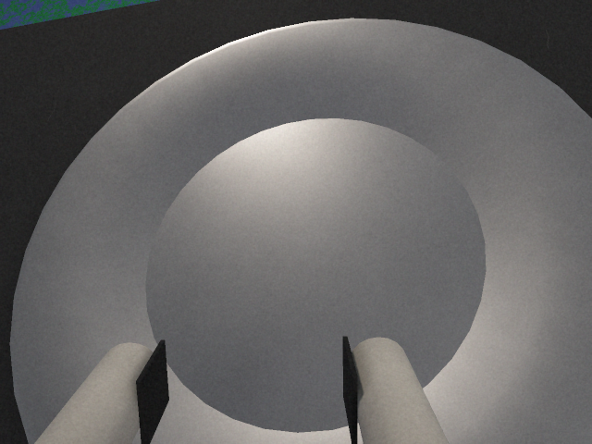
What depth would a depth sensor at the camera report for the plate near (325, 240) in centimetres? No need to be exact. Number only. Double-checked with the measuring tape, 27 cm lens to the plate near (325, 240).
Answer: 27
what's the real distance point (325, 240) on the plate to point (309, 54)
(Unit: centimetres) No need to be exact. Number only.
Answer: 12
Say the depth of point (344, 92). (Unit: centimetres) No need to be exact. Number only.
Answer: 31
